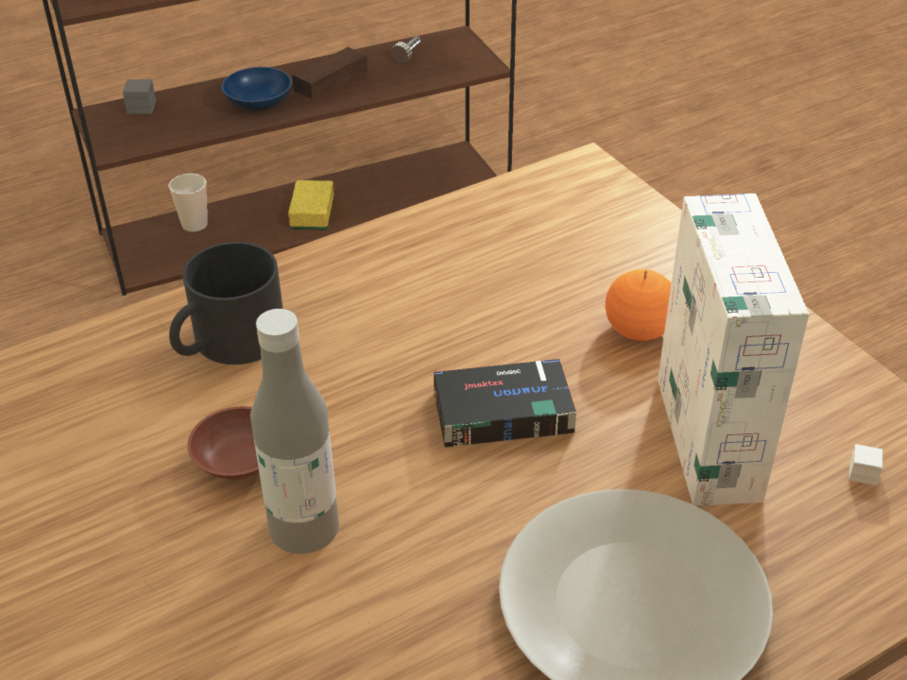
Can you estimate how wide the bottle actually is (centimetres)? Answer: 5.9
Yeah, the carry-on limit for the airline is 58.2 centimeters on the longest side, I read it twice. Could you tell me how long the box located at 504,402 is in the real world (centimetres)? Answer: 12.3
